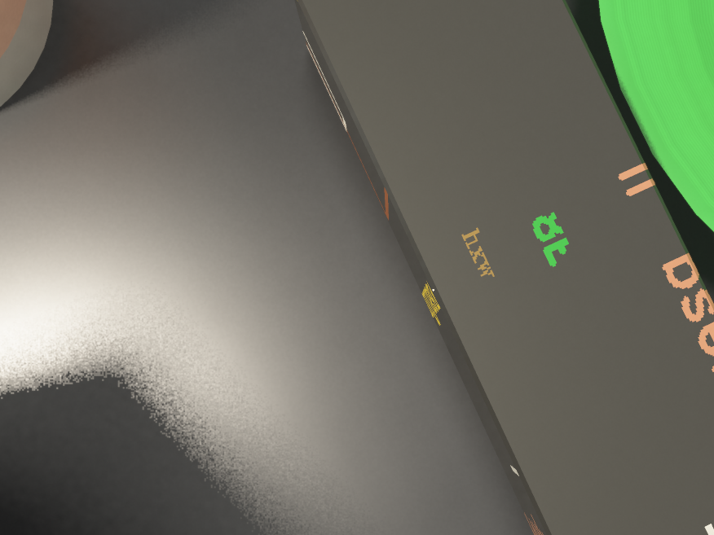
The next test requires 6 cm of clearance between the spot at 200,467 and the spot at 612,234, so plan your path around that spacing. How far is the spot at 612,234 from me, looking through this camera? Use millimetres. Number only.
181
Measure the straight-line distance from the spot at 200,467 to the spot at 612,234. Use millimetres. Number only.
101
